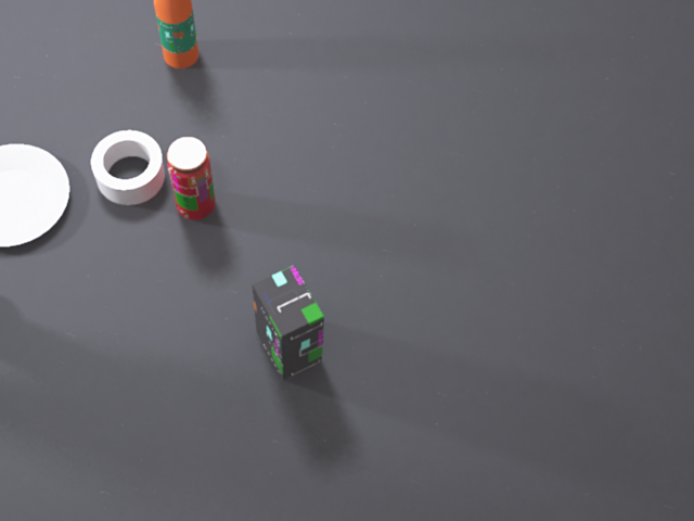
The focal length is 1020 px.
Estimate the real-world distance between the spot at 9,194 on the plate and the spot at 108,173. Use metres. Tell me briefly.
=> Around 0.16 m, point to point.
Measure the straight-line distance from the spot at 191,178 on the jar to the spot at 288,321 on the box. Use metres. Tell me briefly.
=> The distance is about 0.29 m.
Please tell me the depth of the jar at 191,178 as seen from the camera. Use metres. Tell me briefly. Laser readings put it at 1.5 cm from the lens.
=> About 1.5 m, going by the photo. Is 1.5 cm a typo?
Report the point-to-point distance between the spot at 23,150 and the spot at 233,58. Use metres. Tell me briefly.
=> Around 0.39 m, point to point.
